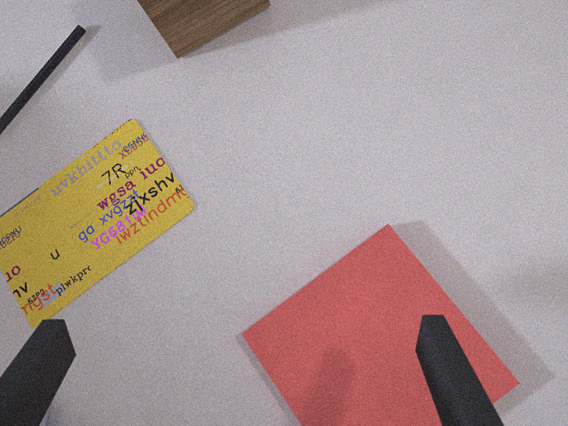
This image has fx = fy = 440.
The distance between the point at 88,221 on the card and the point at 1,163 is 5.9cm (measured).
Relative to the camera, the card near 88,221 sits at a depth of 20.1cm.
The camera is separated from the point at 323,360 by 16.9cm.
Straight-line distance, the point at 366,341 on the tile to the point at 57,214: 15.1cm.
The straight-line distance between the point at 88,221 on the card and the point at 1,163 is 5.9cm.
